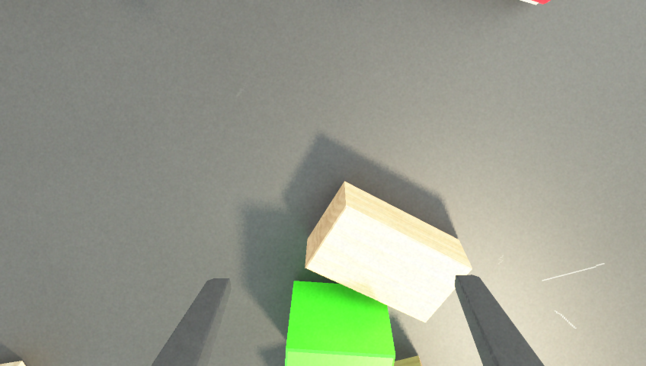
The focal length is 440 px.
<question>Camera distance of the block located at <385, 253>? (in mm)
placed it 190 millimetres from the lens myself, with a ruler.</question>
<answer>190 millimetres.</answer>
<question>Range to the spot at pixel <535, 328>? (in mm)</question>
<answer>Depth: 239 millimetres.</answer>
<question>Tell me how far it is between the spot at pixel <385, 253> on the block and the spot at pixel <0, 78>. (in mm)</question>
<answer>It comes to 178 millimetres.</answer>
